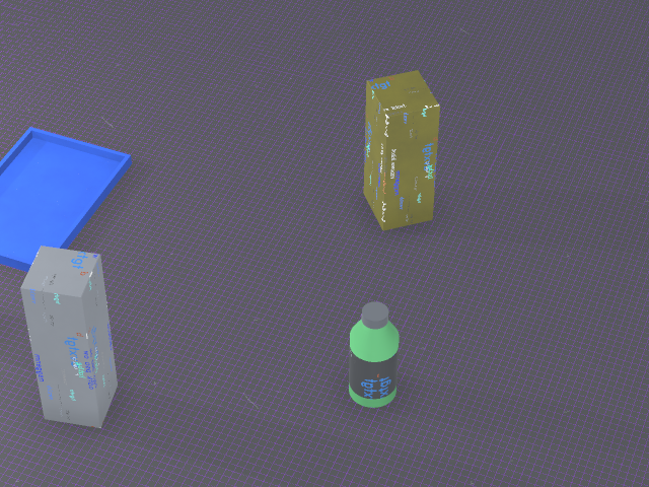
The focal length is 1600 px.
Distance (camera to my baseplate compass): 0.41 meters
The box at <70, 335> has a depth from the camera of 1.73 meters.
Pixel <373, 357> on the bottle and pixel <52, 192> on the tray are 0.56 meters apart.
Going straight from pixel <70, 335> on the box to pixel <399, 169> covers 0.5 meters.
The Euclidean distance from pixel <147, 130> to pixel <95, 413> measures 0.53 meters.
